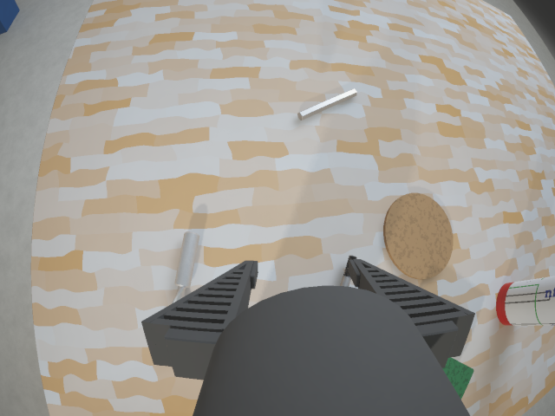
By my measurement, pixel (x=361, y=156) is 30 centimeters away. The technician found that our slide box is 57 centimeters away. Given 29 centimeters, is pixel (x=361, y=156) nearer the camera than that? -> Nope
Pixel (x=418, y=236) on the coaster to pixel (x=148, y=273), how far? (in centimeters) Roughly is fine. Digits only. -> 26
